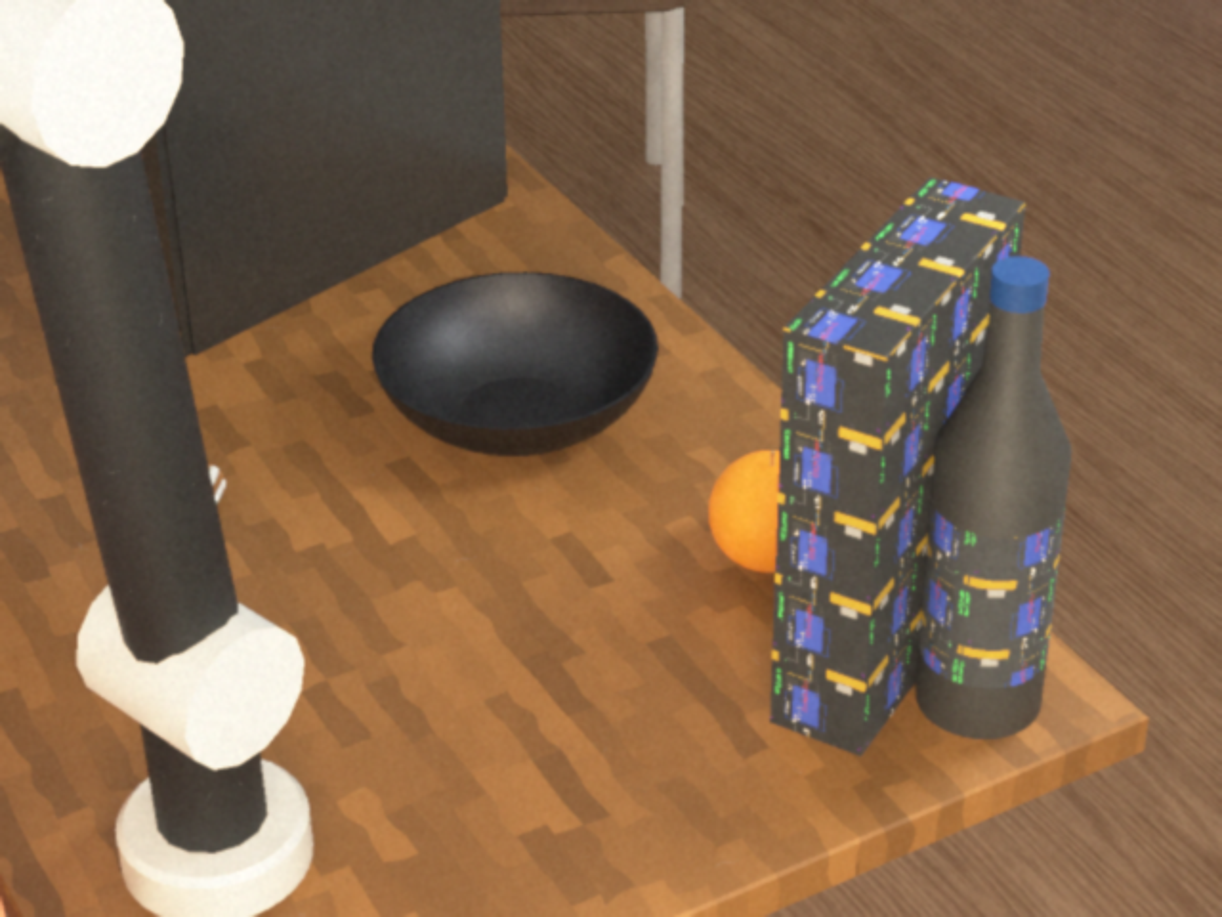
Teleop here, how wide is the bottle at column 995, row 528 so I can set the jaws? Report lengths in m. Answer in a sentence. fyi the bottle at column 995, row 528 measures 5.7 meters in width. 5.7 meters can't be right. It looks like about 0.07 meters.
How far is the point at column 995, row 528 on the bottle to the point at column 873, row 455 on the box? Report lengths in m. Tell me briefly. 0.09 meters
